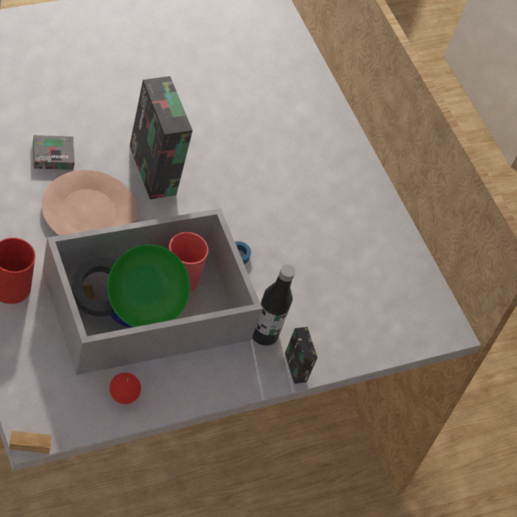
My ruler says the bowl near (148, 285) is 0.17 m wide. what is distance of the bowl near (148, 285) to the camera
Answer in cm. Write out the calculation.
Actual span = 17.0 cm, as given
Endpoints: (108, 291), (188, 276)
Span in the image = sqrt((188 - 108)^2 + (291 - 276)^2) = 81 px
Focal length: about 1500 px
Depth = focal length * actual span / span in the image = 1500 * 17.0 / 81 = 314.8 cm
